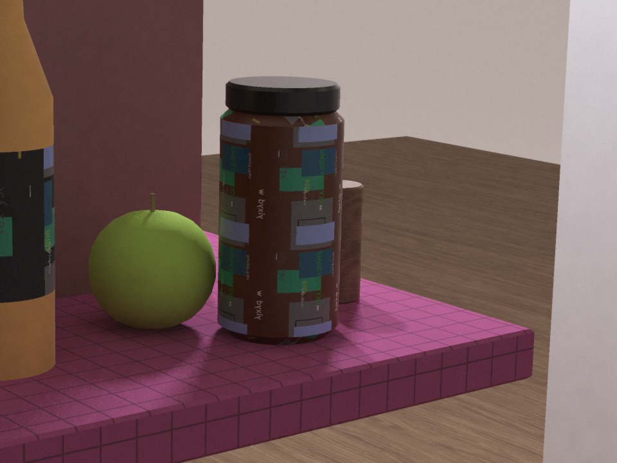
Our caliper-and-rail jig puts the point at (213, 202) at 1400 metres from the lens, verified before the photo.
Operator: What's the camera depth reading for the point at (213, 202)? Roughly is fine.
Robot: 1400 metres can't be right. It looks like about 5.55 metres.
